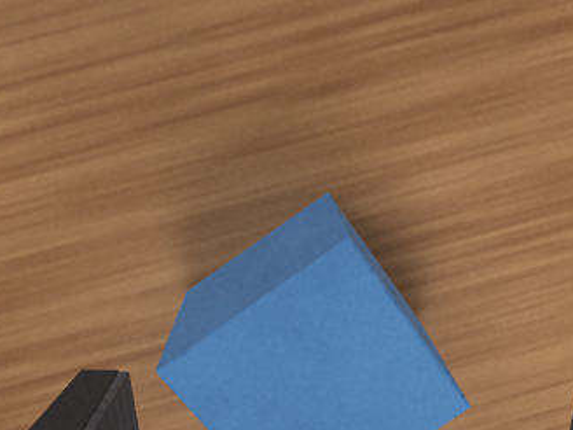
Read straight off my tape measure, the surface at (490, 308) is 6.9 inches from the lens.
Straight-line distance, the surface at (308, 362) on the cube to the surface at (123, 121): 3.2 inches.
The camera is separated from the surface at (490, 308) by 6.9 inches.
